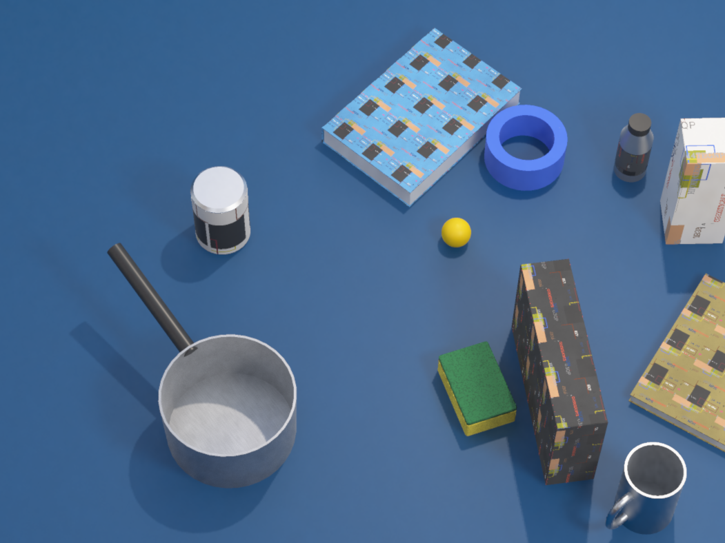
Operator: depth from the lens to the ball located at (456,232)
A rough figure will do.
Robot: about 8ft
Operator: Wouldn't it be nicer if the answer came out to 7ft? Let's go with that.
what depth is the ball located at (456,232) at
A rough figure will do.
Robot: about 8ft
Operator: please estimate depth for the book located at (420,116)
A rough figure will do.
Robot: about 9ft
